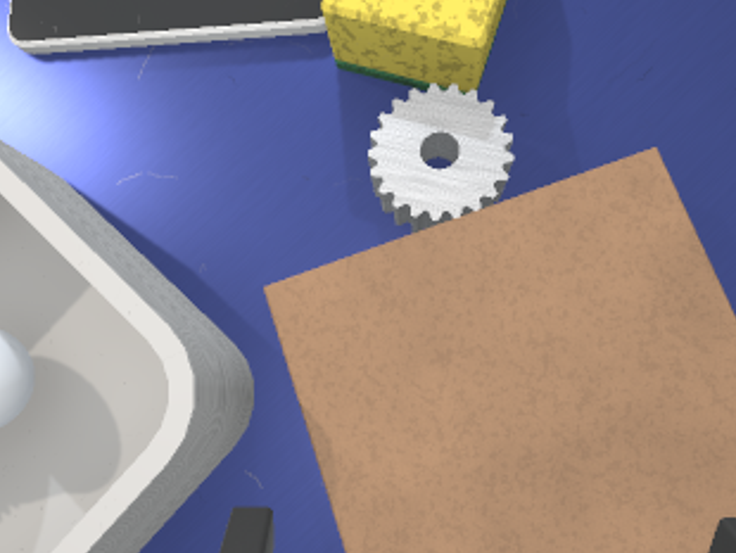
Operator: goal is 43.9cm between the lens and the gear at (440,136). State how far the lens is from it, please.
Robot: approximately 21.8cm
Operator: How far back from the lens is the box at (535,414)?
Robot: approximately 18.5cm
